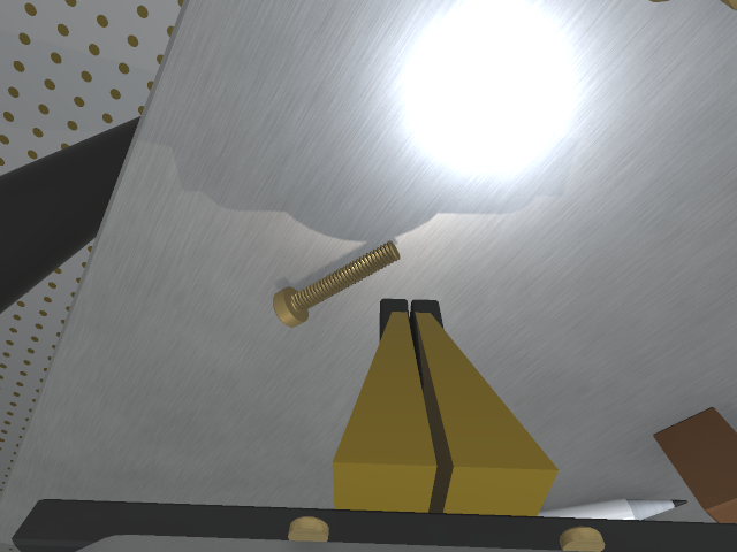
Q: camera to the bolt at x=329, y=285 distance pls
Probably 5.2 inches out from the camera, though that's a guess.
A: 5.8 inches
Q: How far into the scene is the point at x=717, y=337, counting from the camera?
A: 6.9 inches
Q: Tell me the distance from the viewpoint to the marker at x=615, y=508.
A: 9.3 inches
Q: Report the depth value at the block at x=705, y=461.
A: 7.4 inches
